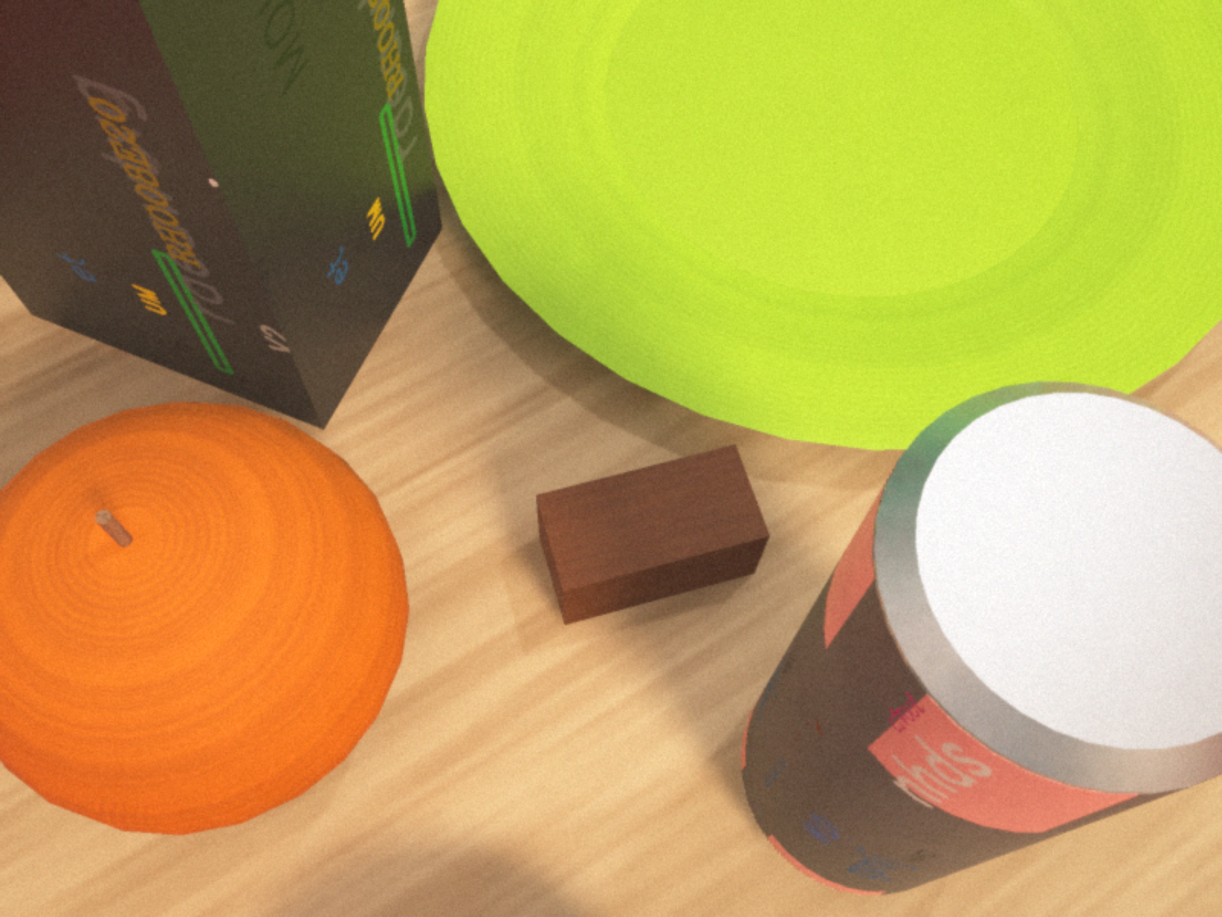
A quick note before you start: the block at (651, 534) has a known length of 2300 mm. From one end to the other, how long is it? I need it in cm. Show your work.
2300 mm can't be right, so I'll go by the picture.
Depth ≈ 25.5 cm
Endpoints: (547, 560), (756, 503)
Span in pixels = √((756 - 547)² + (560 - 503)²) = 217 px
Focal length ≈ 1150 px
Real span = depth × span in pixels / focal length = 25.5 × 217 / 1150 = 4.8 cm
